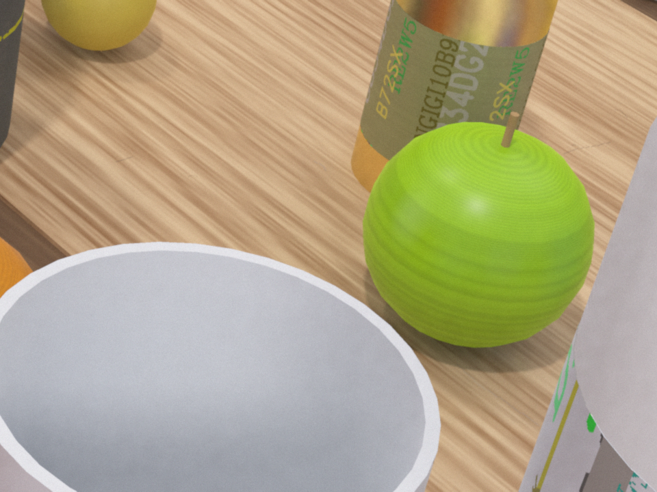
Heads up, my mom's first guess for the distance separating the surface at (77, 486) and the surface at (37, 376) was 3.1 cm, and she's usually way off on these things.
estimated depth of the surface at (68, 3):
59 cm
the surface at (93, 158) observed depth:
55.8 cm
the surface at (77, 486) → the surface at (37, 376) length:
4.2 cm
